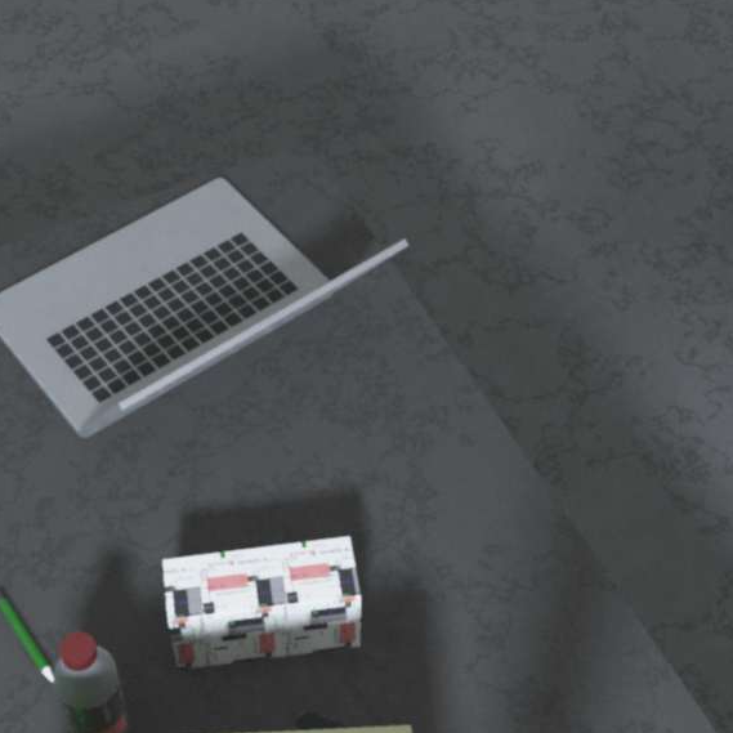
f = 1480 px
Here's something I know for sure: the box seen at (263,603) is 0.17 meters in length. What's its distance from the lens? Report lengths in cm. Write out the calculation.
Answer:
Actual size = 17.0 cm (from the question)
Edge pixels: (168, 615), (359, 591)
Size in pixels = √((359 − 168)² + (615 − 591)²) = 193 px
Distance = focal length × actual size ÷ size in pixels = 1480 × 17.0 ÷ 193 = 130.4 cm
